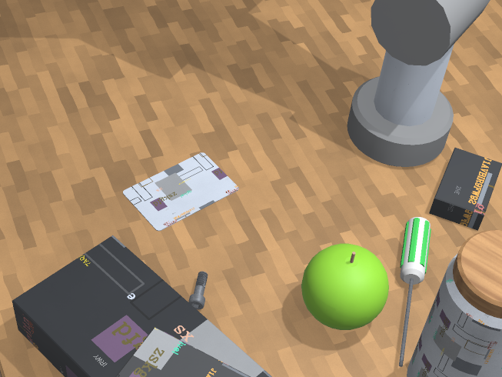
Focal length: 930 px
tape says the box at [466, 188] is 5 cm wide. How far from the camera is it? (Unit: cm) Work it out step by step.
Physical size = 5.0 cm (your figure)
Edge pixels: (442, 180), (490, 197)
Apparent size = √((490 - 442)² + (197 - 180)²) = 51 px
Depth = focal length · physical size / apparent size = 930 · 5.0 / 51 = 91.2 cm
